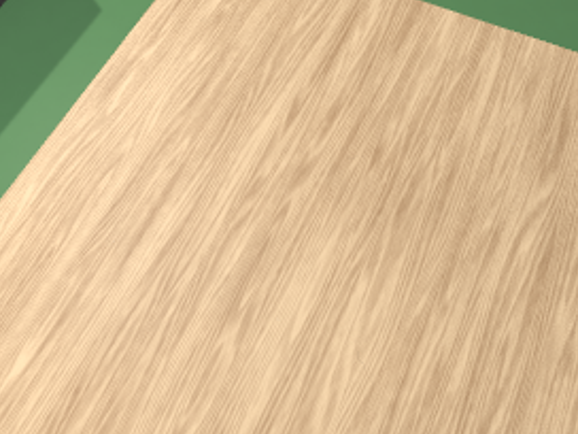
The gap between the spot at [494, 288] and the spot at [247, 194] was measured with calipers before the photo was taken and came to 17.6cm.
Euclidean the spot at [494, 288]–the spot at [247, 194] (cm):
17.6
